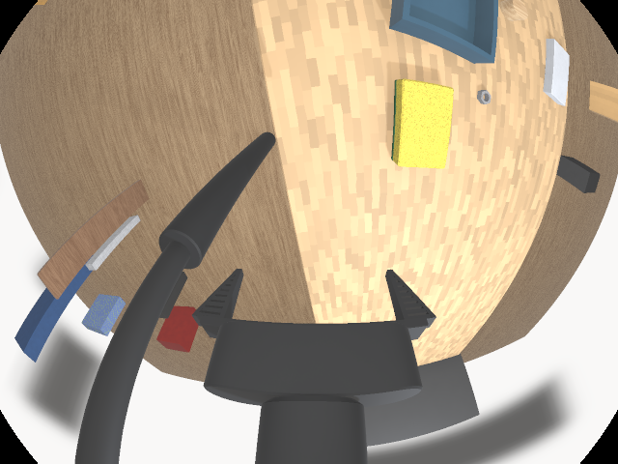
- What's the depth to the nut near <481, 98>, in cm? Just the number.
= 19.7
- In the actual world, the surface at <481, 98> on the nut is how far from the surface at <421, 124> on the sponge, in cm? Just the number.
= 11.9
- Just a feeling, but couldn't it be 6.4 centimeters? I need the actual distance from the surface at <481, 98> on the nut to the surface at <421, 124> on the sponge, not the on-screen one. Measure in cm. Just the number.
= 11.9
